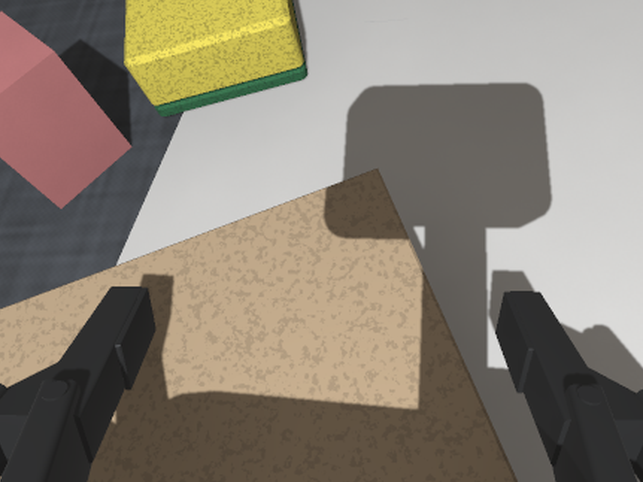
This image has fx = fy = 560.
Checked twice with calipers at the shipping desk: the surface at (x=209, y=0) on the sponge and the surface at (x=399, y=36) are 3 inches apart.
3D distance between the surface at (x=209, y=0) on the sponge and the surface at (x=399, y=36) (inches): 3
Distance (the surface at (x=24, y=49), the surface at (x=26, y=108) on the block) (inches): 0.8
